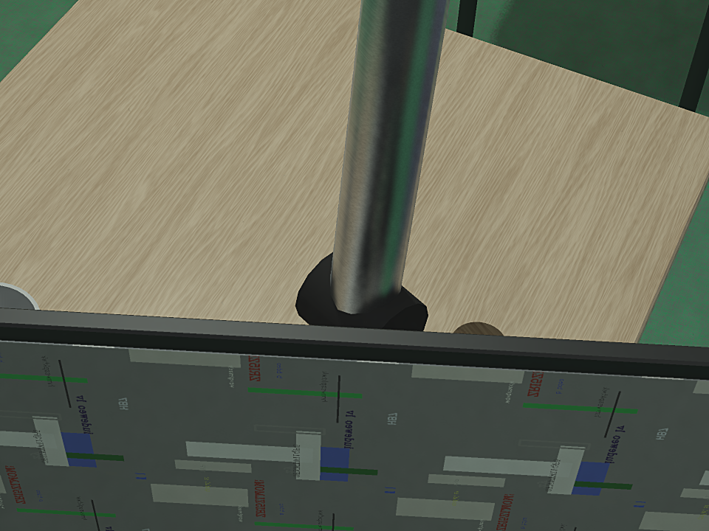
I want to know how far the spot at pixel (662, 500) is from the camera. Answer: 52.9 cm.
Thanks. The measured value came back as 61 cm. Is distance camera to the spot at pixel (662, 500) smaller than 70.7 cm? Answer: Yes.
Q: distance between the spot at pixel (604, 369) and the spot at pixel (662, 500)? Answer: 10.6 cm.
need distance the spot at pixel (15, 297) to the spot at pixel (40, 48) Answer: 41.5 cm.
